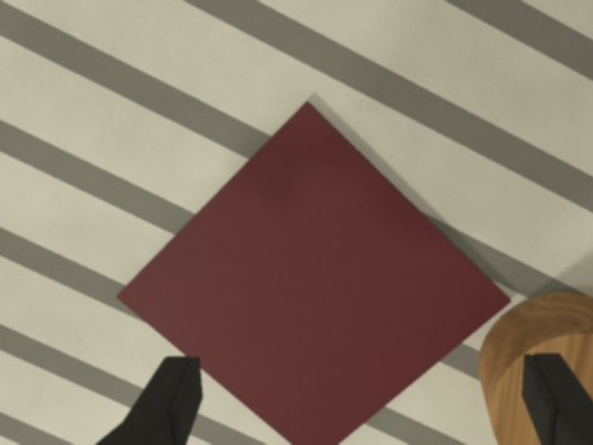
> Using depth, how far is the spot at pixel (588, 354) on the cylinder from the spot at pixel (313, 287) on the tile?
3.6 inches
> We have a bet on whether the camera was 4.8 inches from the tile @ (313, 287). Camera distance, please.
10.2 inches
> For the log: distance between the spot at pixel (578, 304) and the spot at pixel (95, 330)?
6.7 inches
